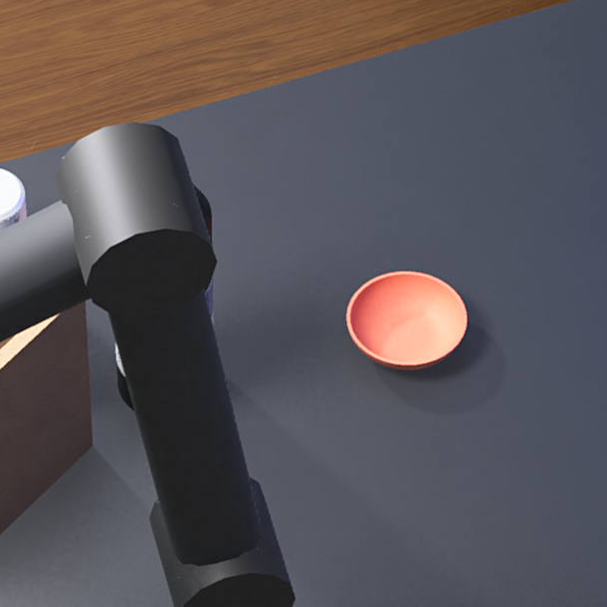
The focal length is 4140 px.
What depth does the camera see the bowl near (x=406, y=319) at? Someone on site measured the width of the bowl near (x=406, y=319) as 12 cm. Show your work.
Real size ≈ 12.0 cm, as given
Opposite edges: (347, 320), (466, 320)
Apparent size = 466 - 347 = 119 px
Depth = focal length * real size / apparent size = 4140 * 12.0 / 119 = 417.5 cm
